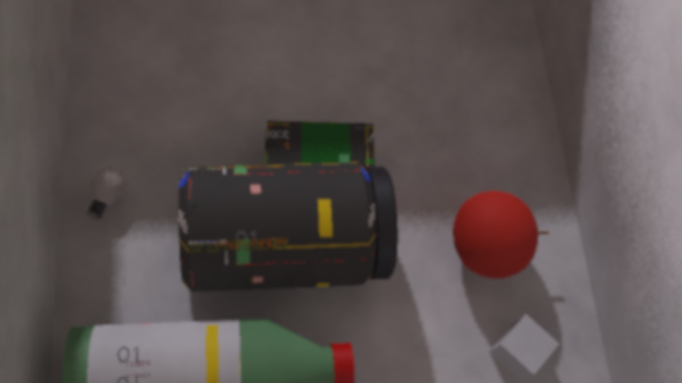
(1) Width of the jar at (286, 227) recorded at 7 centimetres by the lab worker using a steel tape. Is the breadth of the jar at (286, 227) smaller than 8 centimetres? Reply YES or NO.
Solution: YES
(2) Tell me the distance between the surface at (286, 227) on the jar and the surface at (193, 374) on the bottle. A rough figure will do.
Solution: About 9 centimetres
